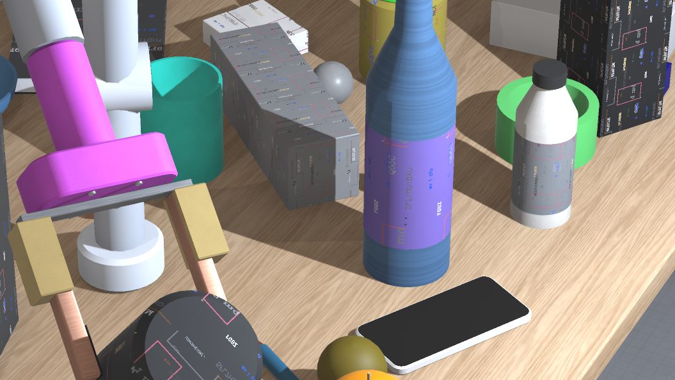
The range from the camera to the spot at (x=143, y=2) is 2.42 metres.
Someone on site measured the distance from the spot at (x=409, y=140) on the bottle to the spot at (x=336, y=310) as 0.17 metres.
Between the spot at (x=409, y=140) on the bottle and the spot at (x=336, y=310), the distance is 0.17 metres.
